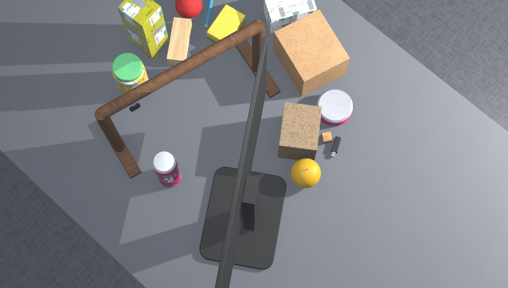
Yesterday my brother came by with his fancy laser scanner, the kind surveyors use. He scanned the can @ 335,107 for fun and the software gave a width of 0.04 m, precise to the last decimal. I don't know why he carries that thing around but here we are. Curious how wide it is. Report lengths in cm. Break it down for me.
True size = 4.0 cm, as given
There's nothing to calculate: the width is 4.0 cm.
